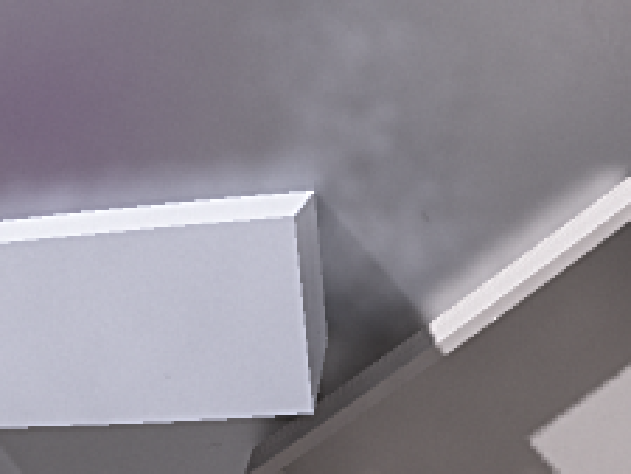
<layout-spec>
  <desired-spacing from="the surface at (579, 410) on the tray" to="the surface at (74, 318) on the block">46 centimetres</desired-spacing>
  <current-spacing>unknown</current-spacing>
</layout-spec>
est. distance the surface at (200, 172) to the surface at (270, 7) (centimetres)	5
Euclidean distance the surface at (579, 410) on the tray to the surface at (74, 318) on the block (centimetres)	13
